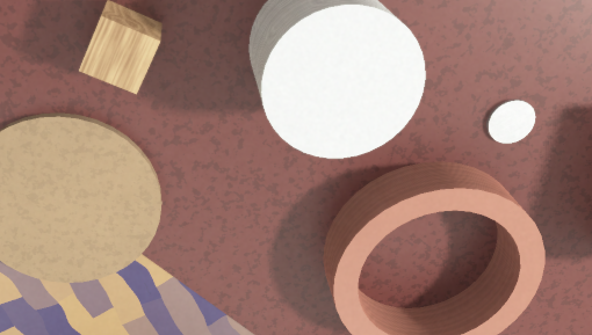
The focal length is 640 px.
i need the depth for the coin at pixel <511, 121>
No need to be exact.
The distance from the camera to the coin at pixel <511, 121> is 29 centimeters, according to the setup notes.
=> 29 centimeters
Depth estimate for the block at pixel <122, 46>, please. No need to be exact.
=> Roughly 22 centimeters
